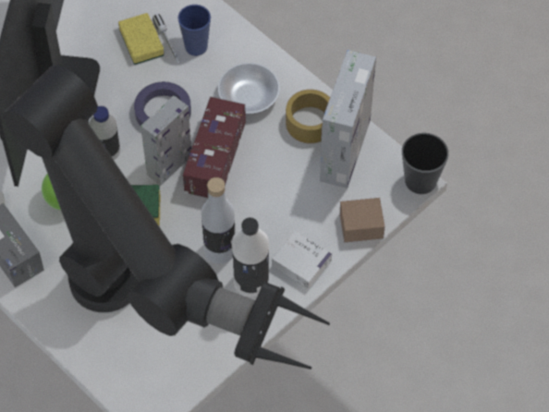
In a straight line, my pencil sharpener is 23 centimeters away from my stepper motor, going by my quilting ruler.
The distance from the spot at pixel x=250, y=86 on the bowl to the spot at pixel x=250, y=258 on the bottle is 49 centimeters.
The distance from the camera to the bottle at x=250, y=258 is 276 centimeters.
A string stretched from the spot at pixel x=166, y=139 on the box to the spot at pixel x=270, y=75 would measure 31 centimeters.
